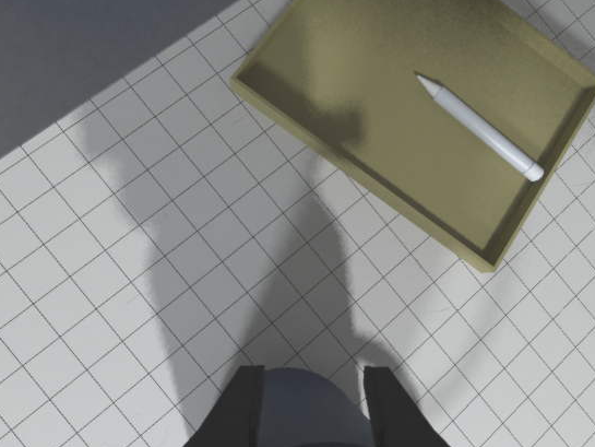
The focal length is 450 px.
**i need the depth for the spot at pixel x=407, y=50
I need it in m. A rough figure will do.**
0.25 m

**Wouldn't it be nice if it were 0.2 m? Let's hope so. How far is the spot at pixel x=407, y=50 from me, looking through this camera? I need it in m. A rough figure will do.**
0.25 m

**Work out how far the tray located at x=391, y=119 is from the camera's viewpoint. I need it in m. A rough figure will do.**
0.25 m

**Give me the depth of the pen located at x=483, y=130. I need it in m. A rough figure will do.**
0.24 m

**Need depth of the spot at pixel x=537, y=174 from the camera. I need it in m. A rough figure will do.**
0.24 m

